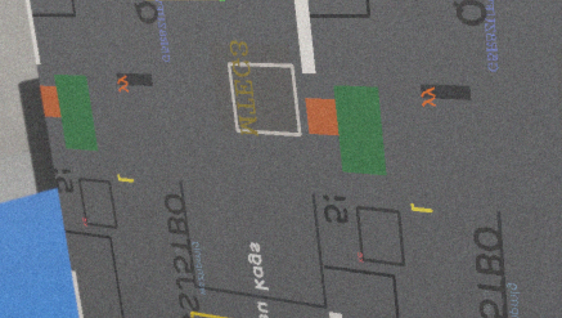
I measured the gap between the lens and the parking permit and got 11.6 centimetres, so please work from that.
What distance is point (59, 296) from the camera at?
70.2 centimetres.

